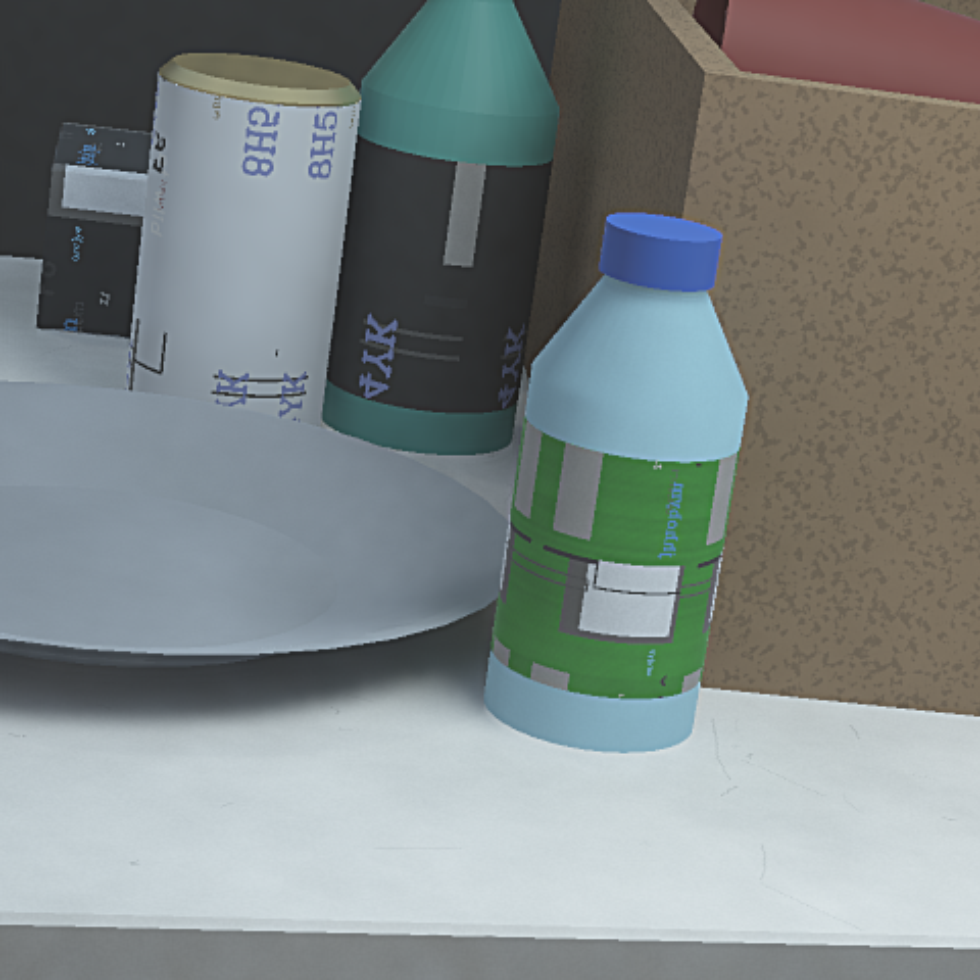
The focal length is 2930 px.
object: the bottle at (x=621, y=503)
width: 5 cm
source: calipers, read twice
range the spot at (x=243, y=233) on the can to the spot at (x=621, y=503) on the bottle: 23 cm
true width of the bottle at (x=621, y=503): 5 cm
